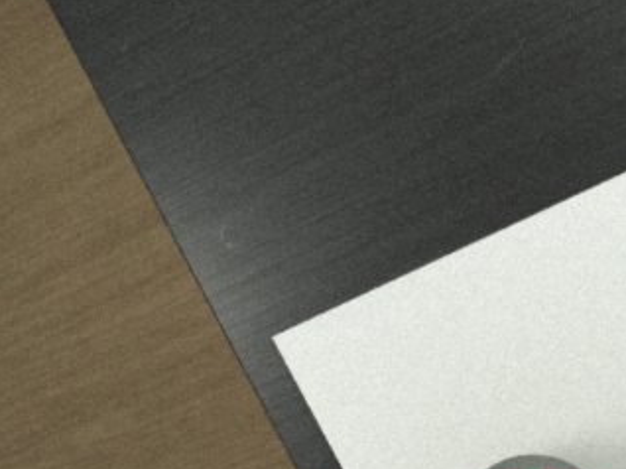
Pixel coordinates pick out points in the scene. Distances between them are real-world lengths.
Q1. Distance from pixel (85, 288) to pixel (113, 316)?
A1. 6 centimetres

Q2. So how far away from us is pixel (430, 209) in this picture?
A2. Approximately 36.8 centimetres.

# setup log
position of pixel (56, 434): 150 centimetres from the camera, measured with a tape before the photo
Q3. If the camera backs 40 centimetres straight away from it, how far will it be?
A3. That would be 190 centimetres.

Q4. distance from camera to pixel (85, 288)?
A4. The depth is 143.3 centimetres.

